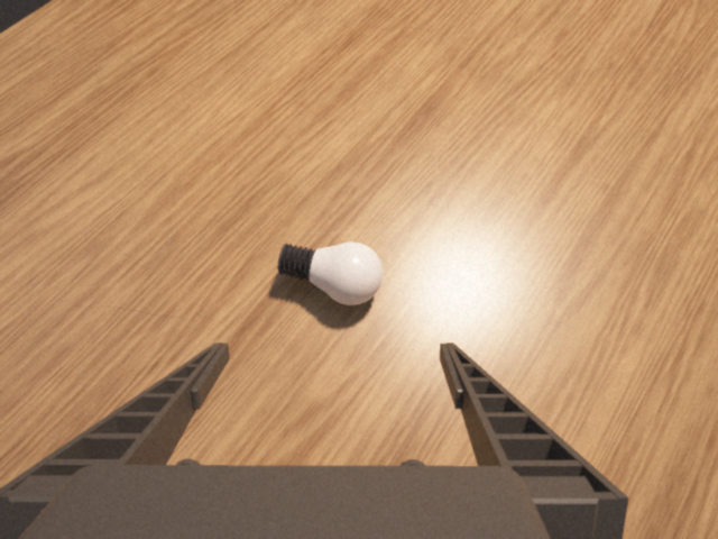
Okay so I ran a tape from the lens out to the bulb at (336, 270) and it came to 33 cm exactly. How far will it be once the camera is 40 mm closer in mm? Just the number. 290
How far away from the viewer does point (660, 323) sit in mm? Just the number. 361
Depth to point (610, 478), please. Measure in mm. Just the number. 316
